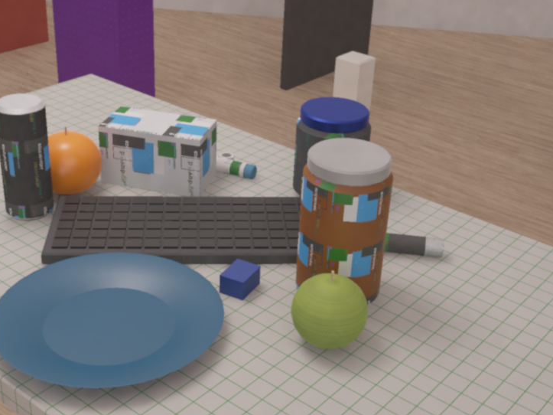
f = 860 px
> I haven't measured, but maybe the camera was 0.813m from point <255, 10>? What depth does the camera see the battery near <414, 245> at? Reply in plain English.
Depth: 0.921m.
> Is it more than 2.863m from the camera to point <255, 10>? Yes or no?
yes
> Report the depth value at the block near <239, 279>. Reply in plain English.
0.836m, roughly.
